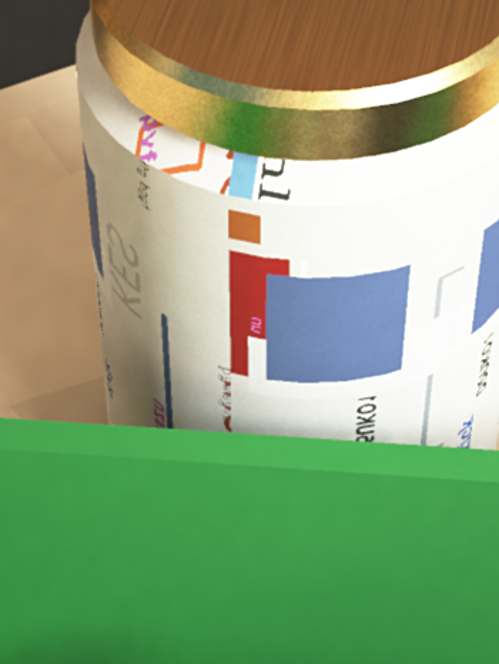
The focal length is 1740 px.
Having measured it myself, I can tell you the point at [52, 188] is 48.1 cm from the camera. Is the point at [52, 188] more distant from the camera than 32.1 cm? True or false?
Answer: True.
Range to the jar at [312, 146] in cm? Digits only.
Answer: 29
